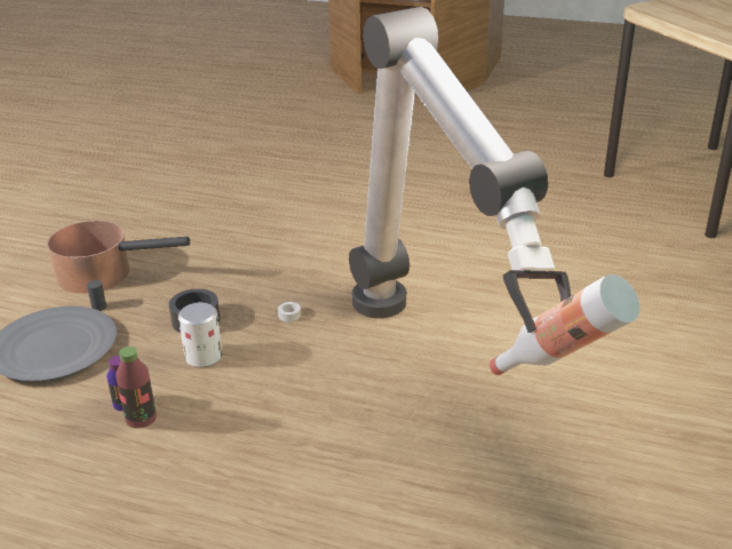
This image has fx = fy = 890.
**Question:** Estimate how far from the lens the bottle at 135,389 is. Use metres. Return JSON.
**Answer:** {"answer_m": 1.58}

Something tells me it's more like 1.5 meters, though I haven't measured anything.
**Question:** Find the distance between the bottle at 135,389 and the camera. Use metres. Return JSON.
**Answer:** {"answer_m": 1.58}

